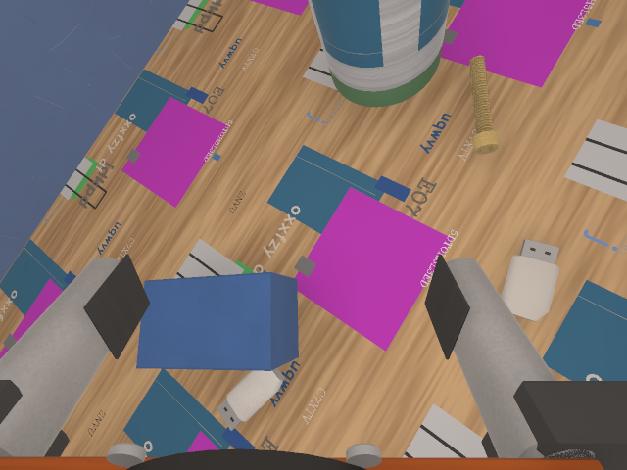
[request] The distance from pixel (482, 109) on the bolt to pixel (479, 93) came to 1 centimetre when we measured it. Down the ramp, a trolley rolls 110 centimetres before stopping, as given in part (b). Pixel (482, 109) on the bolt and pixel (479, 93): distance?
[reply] 1 centimetre.
